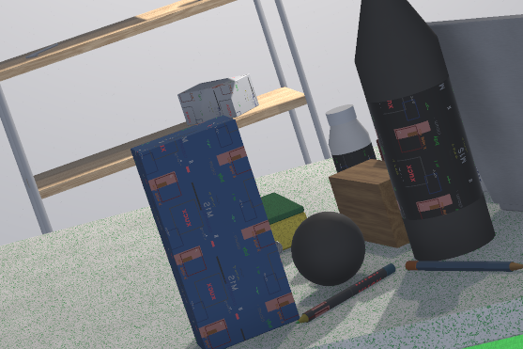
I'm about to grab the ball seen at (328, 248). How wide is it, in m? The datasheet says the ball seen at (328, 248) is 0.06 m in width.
0.06 m
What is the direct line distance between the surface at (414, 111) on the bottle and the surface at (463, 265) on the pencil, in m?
0.13 m
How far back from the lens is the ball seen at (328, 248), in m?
1.36 m
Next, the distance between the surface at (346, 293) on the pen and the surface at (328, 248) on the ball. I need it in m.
0.04 m
